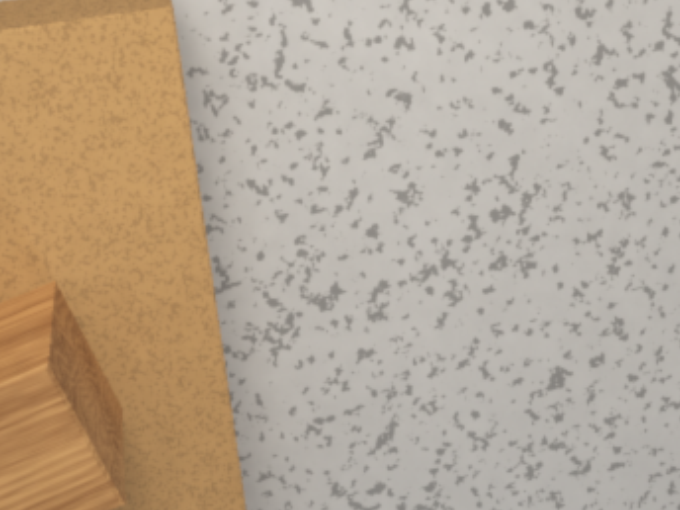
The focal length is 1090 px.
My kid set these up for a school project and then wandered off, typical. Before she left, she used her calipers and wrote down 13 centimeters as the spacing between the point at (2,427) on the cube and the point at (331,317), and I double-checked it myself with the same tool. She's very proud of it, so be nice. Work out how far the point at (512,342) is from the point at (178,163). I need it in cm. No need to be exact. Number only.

15

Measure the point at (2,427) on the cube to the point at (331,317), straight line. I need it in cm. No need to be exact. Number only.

13

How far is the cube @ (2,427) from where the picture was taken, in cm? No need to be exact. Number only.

26

